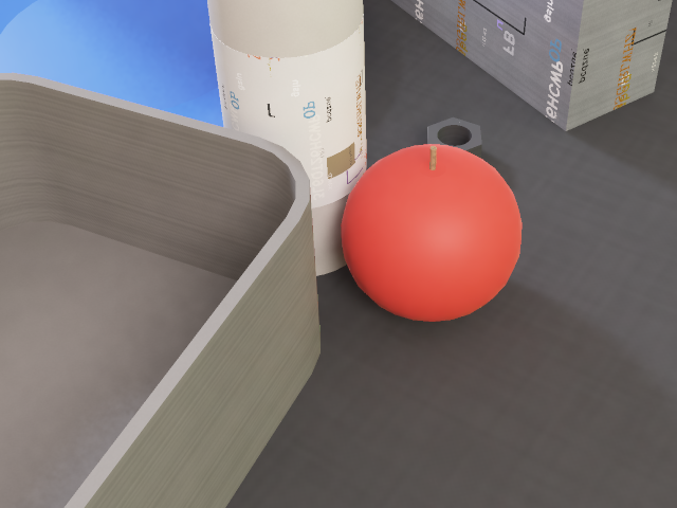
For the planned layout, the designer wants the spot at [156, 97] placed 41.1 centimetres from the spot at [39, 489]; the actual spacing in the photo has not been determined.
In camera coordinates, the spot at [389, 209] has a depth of 41.6 centimetres.
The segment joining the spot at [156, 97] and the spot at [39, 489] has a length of 24.8 centimetres.
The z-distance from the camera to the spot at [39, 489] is 39.8 centimetres.
